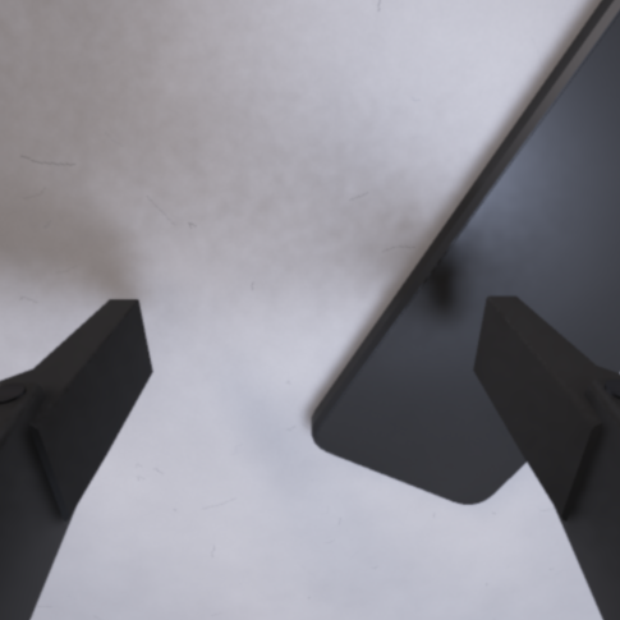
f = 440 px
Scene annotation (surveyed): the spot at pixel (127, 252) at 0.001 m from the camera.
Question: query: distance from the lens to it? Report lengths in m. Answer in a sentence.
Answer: I think there's been a mix-up: it looks like 0.118 m, not 0.001 m.

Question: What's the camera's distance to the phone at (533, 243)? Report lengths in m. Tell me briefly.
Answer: Close to 0.111 m.

